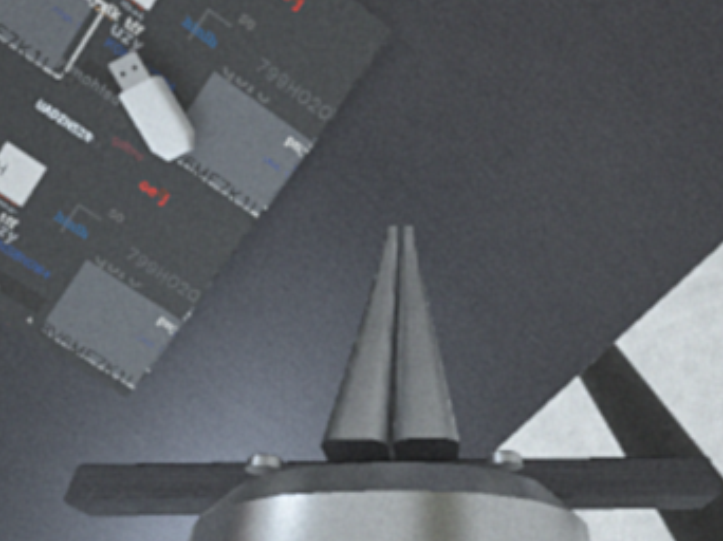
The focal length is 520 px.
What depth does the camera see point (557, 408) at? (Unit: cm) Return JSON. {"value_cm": 126.3}
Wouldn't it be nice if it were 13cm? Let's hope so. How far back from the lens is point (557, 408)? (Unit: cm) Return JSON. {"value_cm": 126.3}
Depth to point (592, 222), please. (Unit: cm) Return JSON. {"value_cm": 23}
